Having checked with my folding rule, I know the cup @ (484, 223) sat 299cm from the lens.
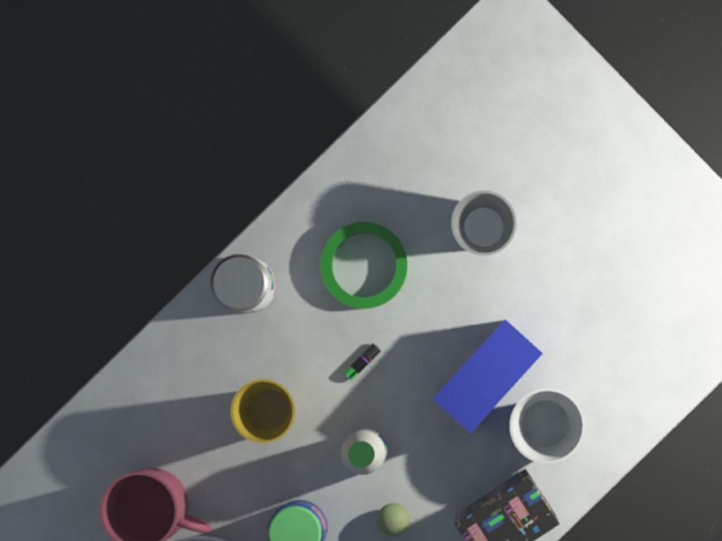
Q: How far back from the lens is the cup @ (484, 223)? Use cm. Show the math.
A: Depth ≈ 299.0 cm, as given
Answer: 299.0 cm
